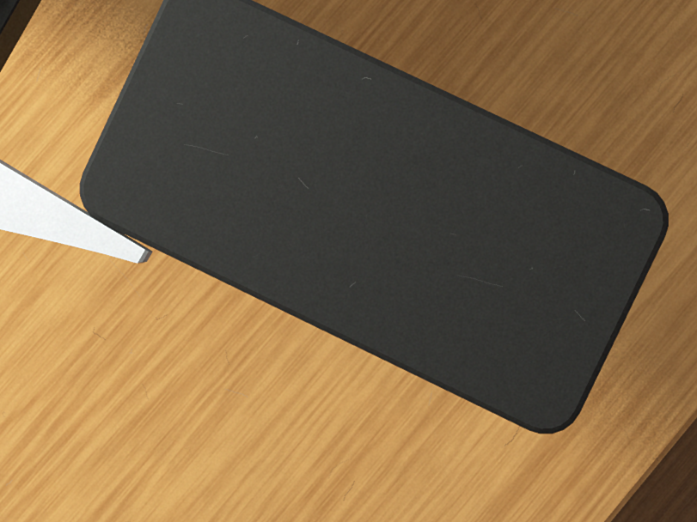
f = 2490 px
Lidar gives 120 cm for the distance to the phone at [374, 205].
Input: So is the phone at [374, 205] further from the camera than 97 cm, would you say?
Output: Yes
